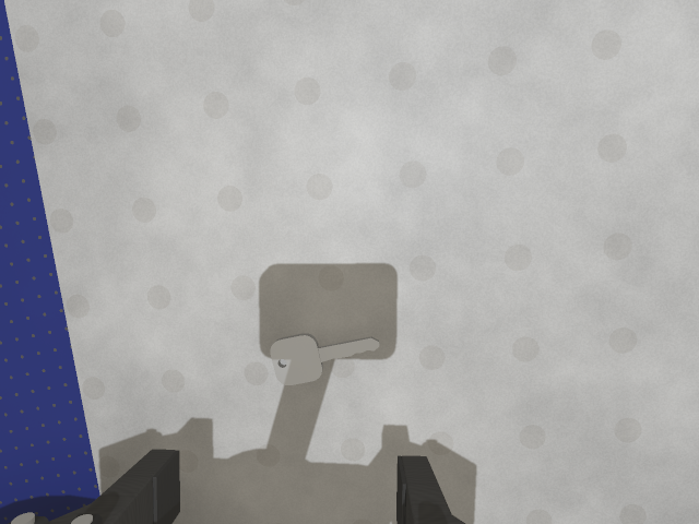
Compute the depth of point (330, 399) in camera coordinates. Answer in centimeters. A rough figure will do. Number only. 18
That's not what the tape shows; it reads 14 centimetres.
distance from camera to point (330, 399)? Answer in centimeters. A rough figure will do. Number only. 14
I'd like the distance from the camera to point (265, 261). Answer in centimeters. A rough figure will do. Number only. 14
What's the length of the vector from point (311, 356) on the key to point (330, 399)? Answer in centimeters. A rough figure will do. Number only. 2
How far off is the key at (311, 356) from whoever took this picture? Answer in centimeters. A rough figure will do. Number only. 14
